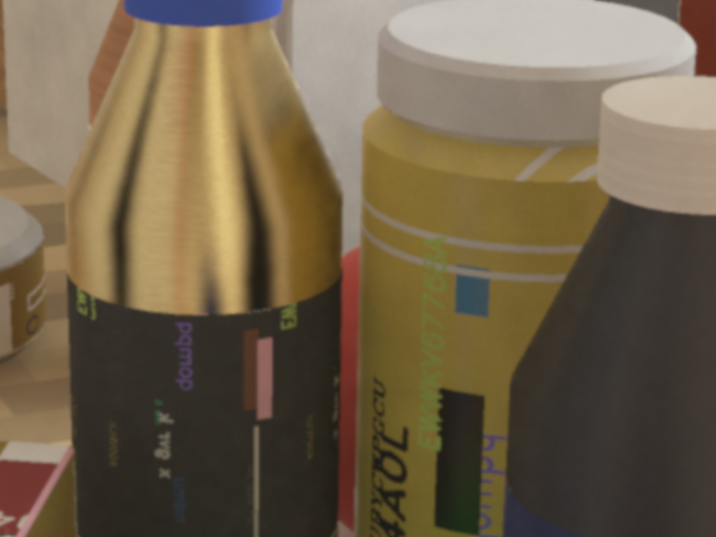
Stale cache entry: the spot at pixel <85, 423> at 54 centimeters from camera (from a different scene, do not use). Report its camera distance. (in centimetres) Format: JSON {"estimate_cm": 44.7}
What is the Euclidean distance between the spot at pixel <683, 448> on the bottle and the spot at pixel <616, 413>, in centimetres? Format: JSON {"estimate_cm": 1.1}
